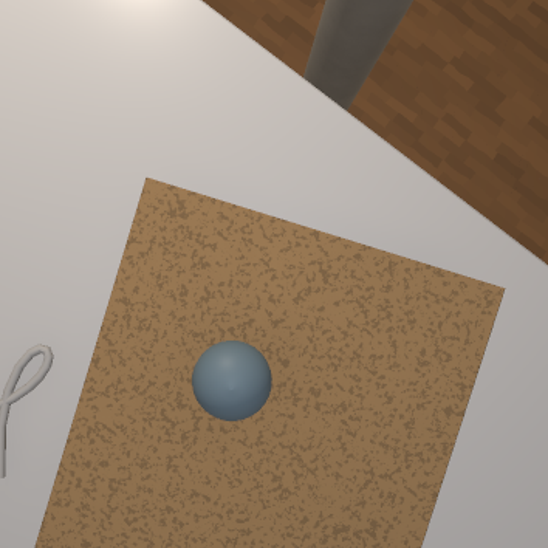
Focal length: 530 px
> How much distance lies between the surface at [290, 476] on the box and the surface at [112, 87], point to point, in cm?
30.1 centimetres
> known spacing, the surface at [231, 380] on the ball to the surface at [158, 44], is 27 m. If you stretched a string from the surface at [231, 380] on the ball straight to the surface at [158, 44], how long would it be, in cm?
Roughly 27 centimetres. The 27 m figure must have the wrong number or unit.
